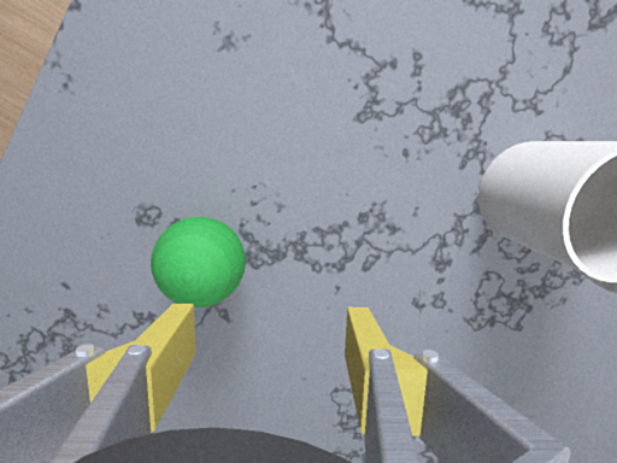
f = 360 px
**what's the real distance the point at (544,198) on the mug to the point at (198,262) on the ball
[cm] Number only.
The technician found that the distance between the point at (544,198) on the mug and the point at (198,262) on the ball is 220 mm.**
22

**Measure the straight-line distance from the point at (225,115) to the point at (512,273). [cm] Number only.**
27.5

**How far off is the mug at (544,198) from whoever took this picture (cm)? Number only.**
22.1

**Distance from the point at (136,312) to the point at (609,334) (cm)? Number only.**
42.8

